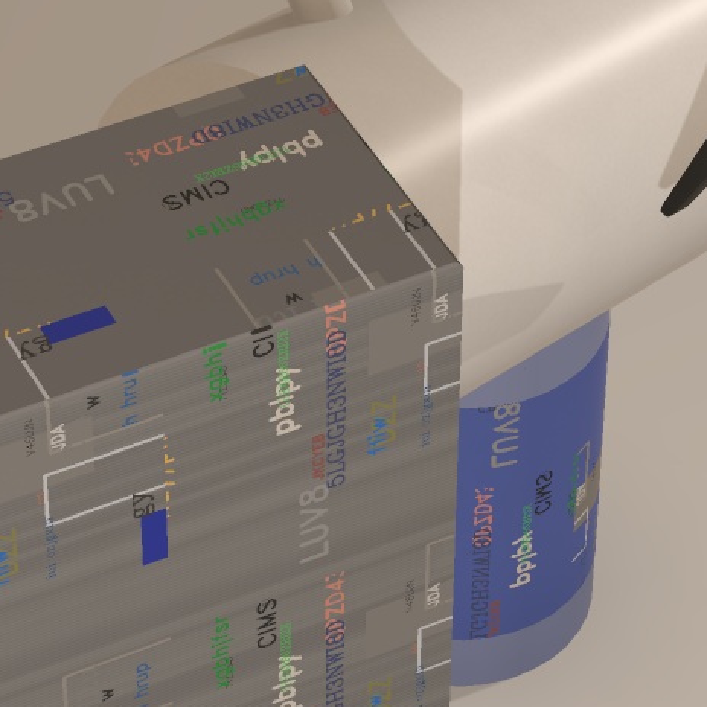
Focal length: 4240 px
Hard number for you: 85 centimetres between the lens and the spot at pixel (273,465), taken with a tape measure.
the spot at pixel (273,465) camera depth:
85 centimetres
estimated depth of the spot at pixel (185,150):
86 centimetres
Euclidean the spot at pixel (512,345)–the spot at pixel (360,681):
11 centimetres
